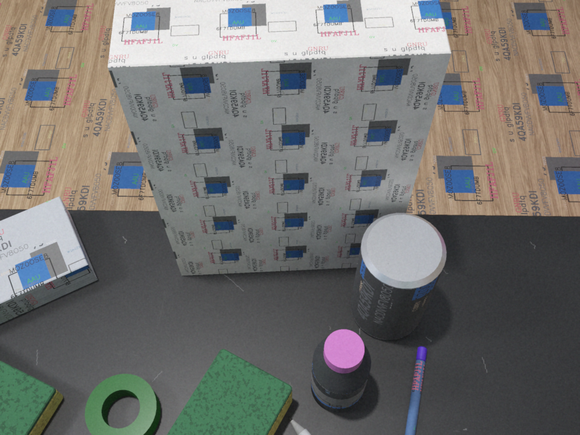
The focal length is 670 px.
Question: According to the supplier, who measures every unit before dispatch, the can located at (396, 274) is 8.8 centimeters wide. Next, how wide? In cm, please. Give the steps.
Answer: Actual size = 8.8 cm (as stated)
No estimate is needed, so the answer is 8.8 cm.
